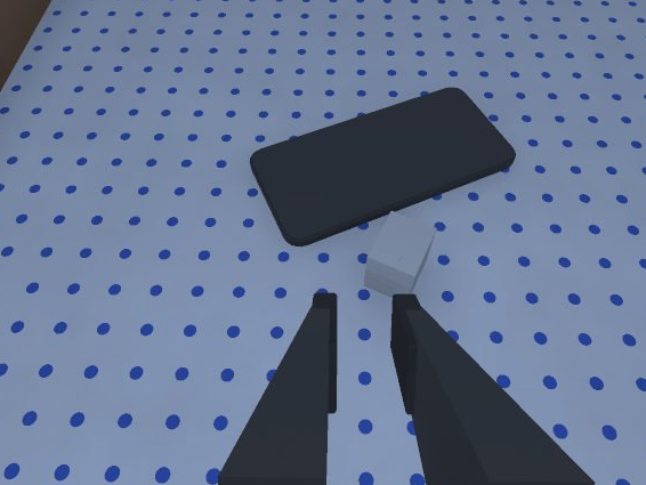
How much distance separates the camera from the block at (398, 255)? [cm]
24.5 cm

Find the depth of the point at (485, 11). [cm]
40.4 cm

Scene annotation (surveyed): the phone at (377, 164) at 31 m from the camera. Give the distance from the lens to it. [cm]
Roughly 30.8 cm. The 31 m figure must have the wrong number or unit.

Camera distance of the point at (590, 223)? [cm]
29.2 cm

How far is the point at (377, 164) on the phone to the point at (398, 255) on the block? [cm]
8.3 cm

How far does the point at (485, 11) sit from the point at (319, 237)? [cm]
26.3 cm

